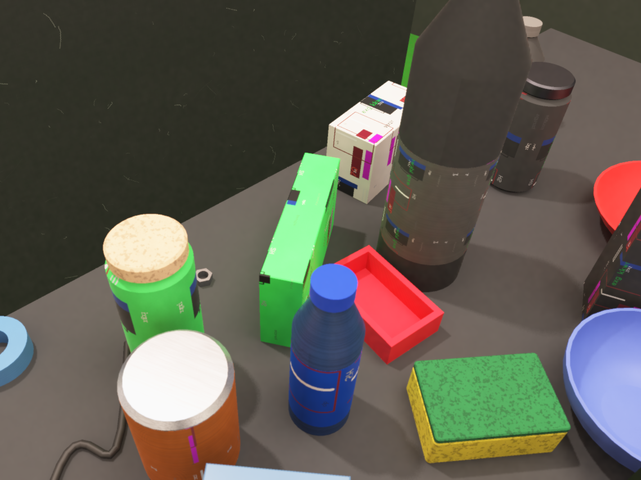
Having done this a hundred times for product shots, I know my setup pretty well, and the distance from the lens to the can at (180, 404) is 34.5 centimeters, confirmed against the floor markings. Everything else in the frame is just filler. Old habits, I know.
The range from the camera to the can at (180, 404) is 34.5 centimeters.
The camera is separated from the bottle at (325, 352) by 37.3 centimeters.
